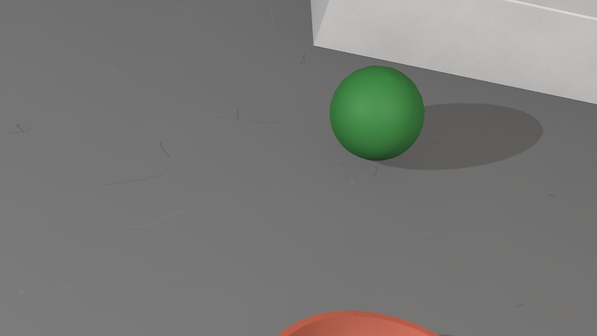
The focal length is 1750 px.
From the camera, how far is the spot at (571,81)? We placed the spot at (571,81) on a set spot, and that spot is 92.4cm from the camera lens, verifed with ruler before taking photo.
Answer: 92.4cm
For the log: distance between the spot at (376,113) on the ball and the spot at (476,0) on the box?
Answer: 11.1cm
